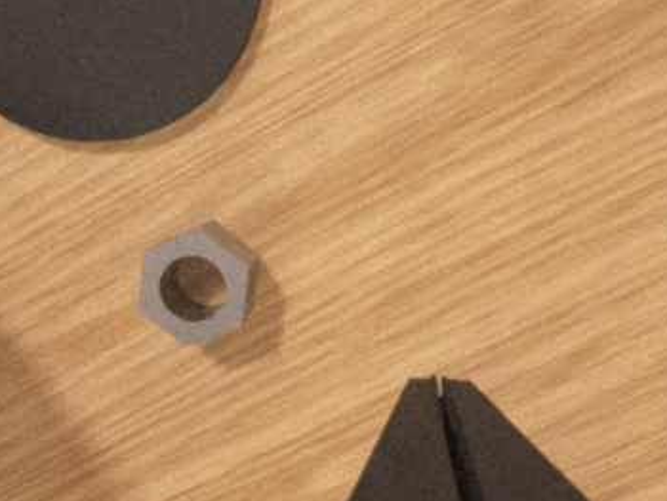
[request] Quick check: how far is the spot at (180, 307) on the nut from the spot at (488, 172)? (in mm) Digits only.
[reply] 84
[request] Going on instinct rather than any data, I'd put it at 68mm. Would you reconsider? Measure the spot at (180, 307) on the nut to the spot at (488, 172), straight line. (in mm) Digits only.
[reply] 84
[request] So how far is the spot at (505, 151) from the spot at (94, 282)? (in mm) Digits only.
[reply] 111
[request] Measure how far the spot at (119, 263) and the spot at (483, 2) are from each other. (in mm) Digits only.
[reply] 113
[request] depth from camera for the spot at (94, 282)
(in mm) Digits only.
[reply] 179
